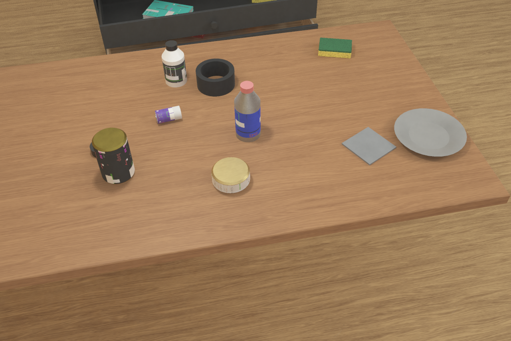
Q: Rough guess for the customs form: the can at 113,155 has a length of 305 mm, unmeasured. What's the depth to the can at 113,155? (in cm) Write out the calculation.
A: True span: about 12.6 cm
Edge pixels: (106, 128), (120, 183)
Span in the image = sqrt((120 - 106)^2 + (183 - 128)^2) = 57 px
Focal length: about 560 px
Depth = focal length * true span / span in the image = 560 * 12.6 / 57 = 123.8 cm
